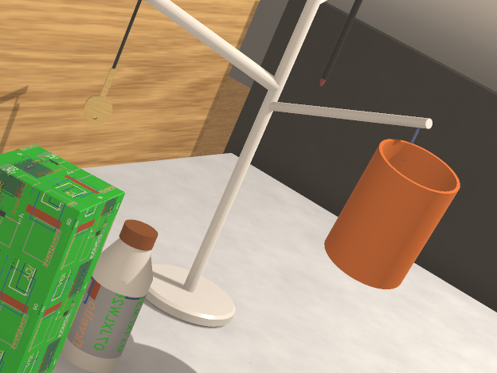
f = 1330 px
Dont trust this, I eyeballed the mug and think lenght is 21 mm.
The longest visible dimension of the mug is 127 mm.
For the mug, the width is 74 mm.
